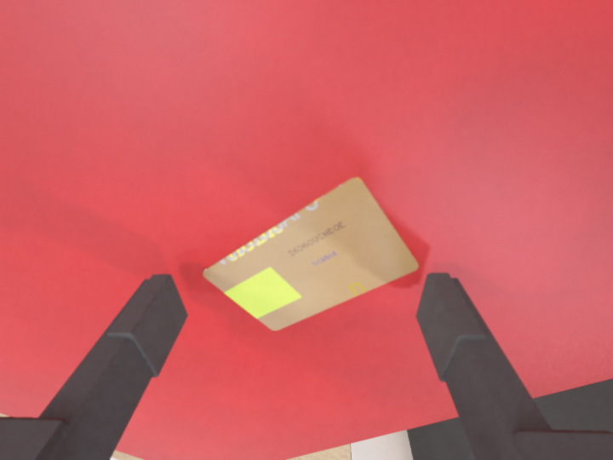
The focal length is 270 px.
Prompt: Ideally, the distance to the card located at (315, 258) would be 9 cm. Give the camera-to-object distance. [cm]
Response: roughly 11.9 cm

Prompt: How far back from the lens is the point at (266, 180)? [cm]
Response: roughly 10 cm

